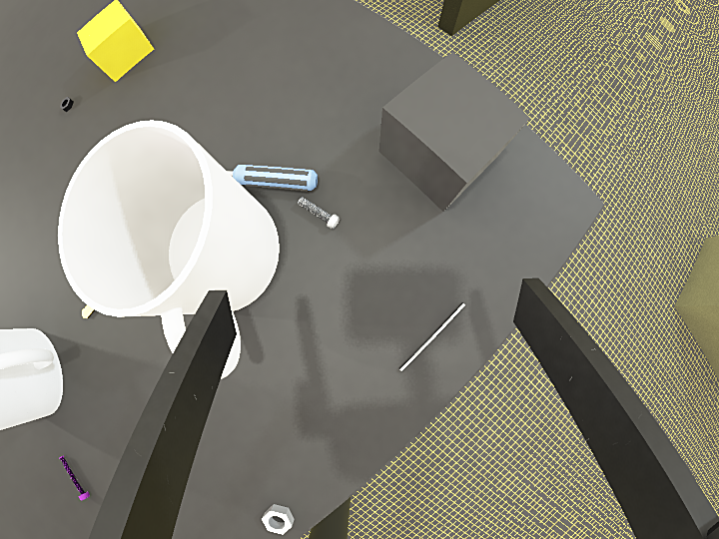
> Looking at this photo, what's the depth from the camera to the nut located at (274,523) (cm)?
About 21.7 cm from the camera.
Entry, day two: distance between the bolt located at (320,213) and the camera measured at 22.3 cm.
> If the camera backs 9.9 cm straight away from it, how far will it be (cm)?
Going by the figure you gave, it's 32.2 cm.
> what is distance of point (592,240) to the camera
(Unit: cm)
97.6 cm.
